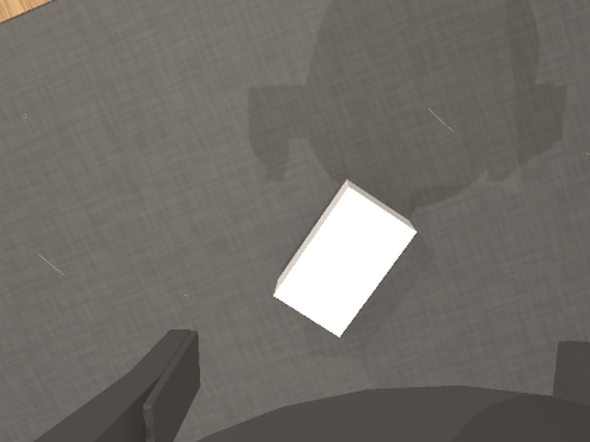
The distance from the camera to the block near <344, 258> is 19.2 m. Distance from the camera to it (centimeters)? That 19.2 m doesn't fit this picture. I'd estimate 19.2 cm.
